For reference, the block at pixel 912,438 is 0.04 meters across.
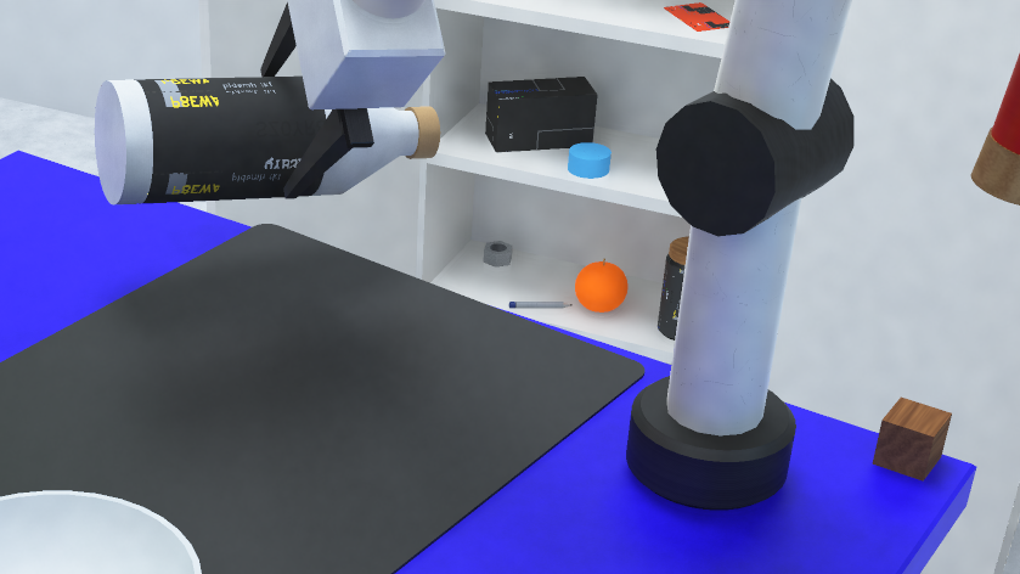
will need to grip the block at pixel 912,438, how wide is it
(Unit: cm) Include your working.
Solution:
Actual span ≈ 4.0 cm (as stated)
Answer: 4.0 cm
